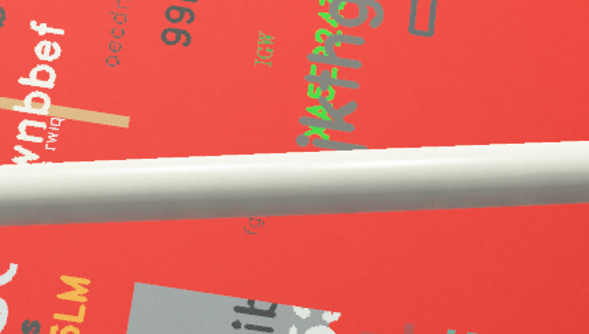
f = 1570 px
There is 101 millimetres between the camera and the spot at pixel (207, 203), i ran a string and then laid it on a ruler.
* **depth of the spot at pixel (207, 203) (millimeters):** 101
